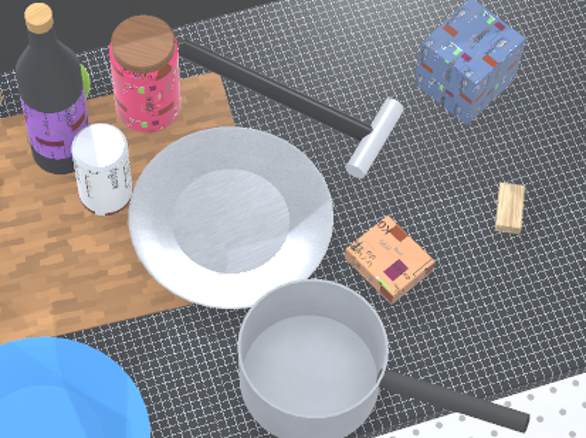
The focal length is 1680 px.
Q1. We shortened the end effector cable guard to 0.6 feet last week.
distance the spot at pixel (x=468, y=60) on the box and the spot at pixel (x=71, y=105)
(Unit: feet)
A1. 1.6 feet.

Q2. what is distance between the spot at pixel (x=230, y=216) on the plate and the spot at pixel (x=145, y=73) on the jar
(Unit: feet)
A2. 0.7 feet.

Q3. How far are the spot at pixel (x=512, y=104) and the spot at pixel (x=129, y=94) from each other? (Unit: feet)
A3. 1.6 feet.

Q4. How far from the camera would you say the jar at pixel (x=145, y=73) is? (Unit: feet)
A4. 6.6 feet.

